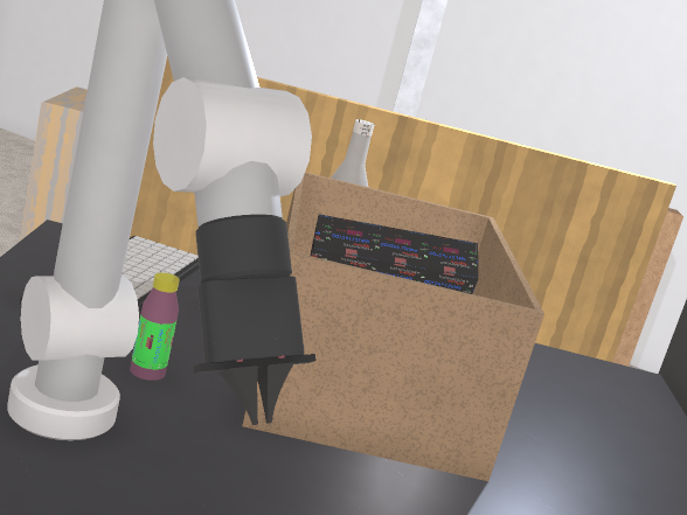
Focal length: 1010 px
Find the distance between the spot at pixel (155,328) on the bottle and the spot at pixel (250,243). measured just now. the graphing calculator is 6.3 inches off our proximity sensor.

Approximately 19 inches

